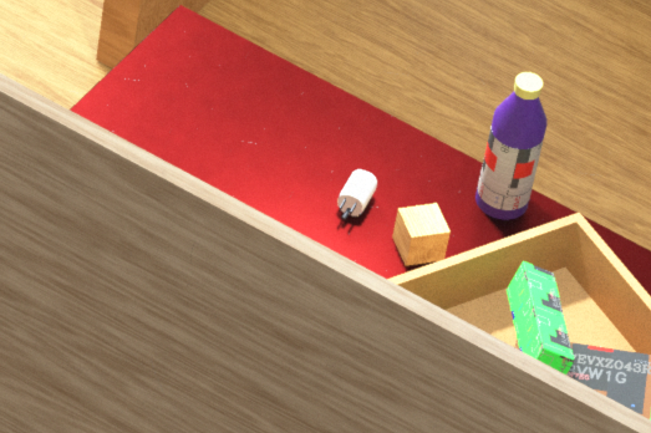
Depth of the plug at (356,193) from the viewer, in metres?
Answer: 4.76
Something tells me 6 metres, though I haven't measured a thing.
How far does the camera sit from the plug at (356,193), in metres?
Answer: 4.76
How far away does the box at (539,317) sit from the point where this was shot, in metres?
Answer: 4.54
